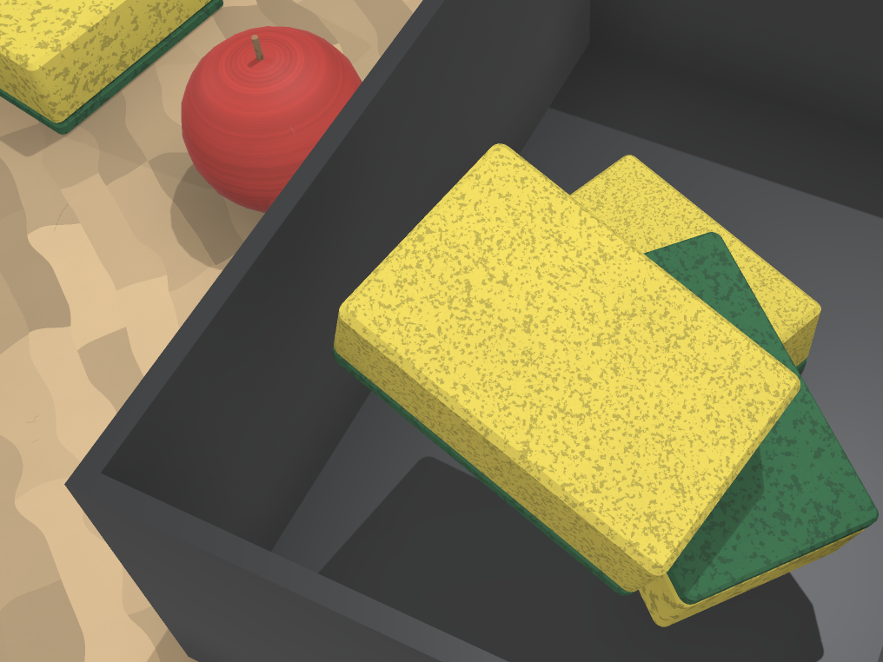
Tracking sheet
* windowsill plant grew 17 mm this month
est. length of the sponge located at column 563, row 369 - 103 mm
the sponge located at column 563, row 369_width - 74 mm
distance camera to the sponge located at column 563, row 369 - 328 mm
